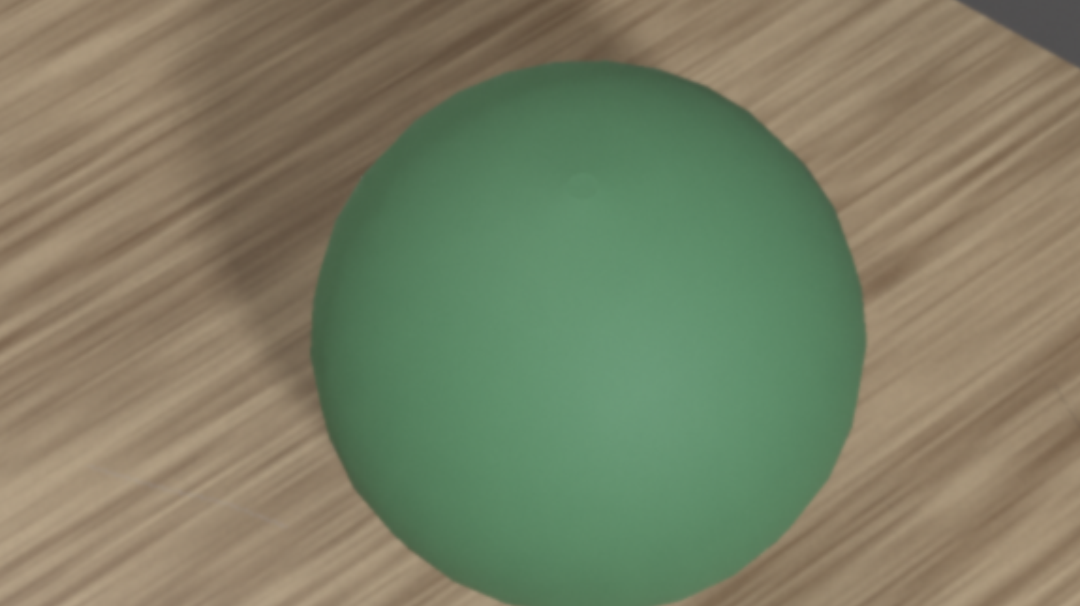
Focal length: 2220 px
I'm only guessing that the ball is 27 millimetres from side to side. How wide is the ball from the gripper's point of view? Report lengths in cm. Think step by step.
Depth ≈ 21.6 cm
Edge pixels: (393, 143), (783, 533)
Size in pixels = √((783 − 393)² + (533 − 143)²) = 552 px
Actual size = depth × size in pixels ÷ focal length = 21.6 × 552 ÷ 2220 = 5.4 cm
